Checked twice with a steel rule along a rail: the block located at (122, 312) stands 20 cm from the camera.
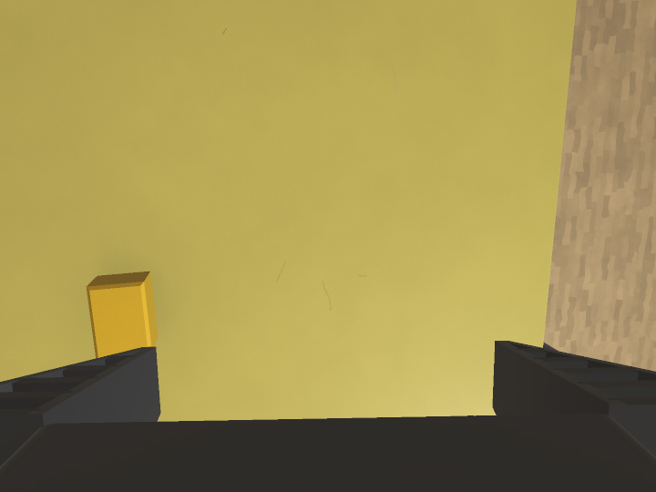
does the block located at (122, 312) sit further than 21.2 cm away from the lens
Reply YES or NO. NO
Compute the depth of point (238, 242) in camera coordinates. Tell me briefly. Depth: 22.4 cm.
